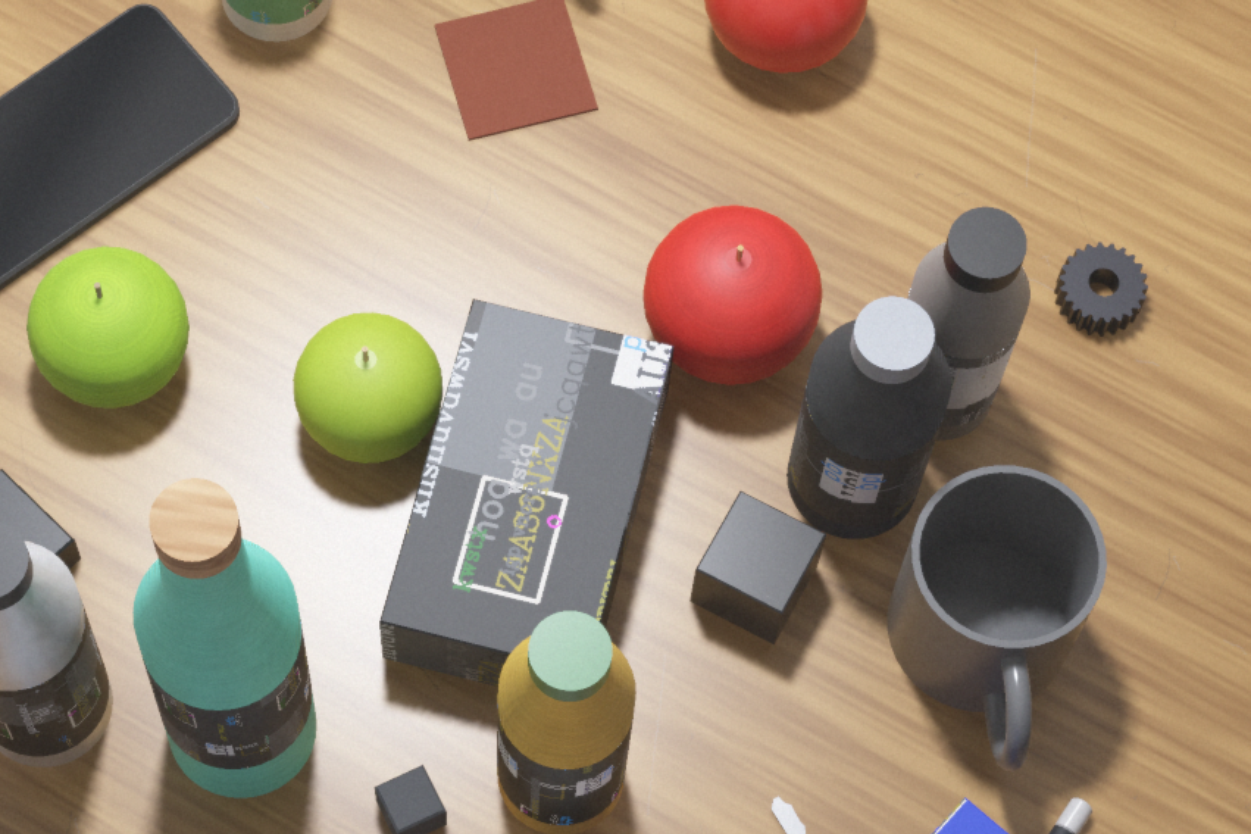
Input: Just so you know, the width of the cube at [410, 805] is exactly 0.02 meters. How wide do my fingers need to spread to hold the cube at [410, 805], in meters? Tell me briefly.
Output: The width of the cube at [410, 805] is 0.02 meters.
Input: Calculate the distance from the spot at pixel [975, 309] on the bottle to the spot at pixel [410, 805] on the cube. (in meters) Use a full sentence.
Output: The segment joining the spot at pixel [975, 309] on the bottle and the spot at pixel [410, 805] on the cube has a length of 0.26 meters.
